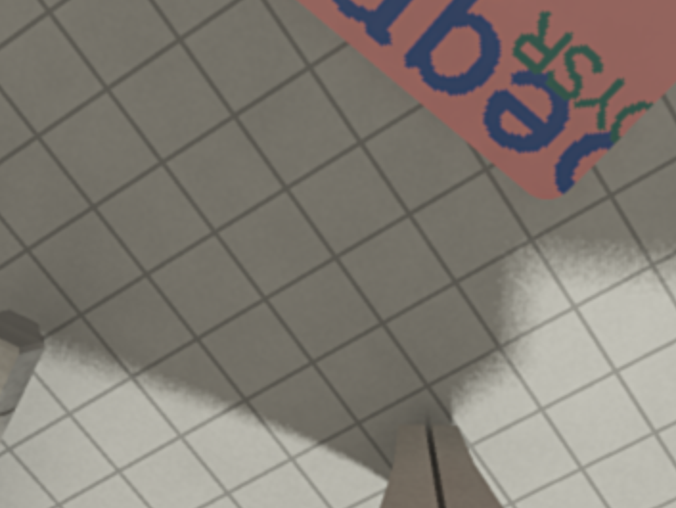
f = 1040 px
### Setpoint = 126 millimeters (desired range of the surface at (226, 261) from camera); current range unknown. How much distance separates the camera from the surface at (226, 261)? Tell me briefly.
Depth: 130 millimeters.

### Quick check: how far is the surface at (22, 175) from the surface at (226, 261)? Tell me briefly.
roughly 27 millimeters

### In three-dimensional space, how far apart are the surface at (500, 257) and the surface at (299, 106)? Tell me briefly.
The distance is about 31 millimeters.

